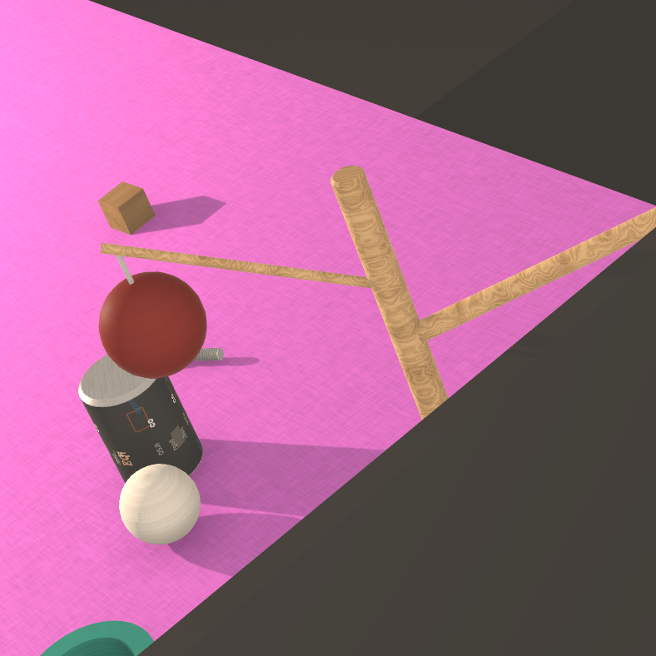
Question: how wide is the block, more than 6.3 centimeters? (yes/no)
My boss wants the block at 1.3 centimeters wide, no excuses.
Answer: No

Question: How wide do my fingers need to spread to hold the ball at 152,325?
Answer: 6.5 centimeters

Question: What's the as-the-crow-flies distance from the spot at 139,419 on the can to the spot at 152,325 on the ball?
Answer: 45.3 centimeters

